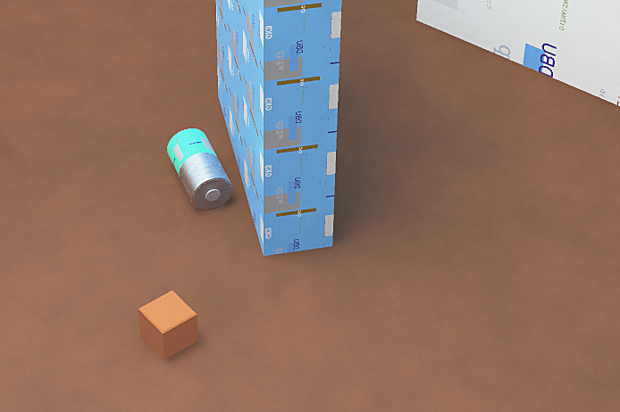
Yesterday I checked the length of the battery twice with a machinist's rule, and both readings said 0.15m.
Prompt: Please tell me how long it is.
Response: 0.15m

